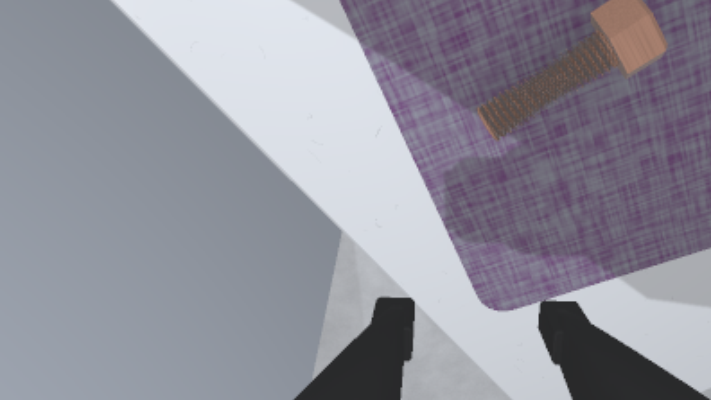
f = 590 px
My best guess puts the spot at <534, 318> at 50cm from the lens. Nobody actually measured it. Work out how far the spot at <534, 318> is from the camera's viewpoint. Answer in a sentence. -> The spot at <534, 318> has a depth from the camera of 28.2cm.
